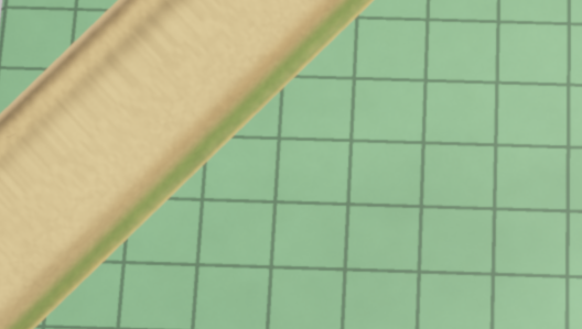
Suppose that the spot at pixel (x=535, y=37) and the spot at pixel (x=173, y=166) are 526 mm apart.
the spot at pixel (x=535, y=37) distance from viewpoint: 1198 mm
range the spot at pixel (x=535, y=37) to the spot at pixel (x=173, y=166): 526 mm
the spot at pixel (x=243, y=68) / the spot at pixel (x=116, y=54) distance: 30 mm
